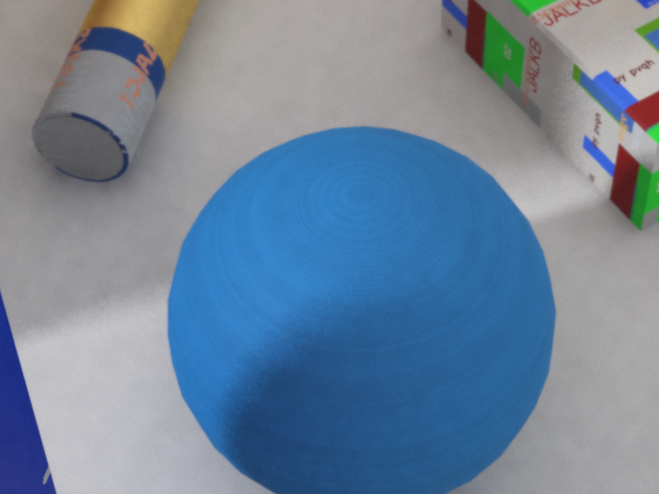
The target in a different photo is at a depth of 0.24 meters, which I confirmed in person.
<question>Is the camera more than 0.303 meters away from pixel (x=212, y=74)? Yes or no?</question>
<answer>Yes.</answer>
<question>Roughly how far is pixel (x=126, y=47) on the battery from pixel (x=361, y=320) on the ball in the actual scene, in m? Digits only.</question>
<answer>0.118</answer>
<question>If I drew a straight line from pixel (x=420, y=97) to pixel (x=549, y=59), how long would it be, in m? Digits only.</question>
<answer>0.035</answer>
